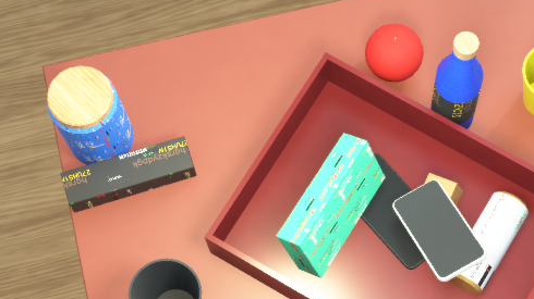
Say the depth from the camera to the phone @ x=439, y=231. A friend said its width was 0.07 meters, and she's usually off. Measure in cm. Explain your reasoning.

Physical span ≈ 6.8 cm
Opposite edges: (416, 245), (461, 216)
Apparent span = √((461 − 416)² + (245 − 216)²) = 54 px
Focal length ≈ 1260 px
Depth = focal length × physical span / apparent span = 1260 × 6.8 / 54 = 158.7 cm
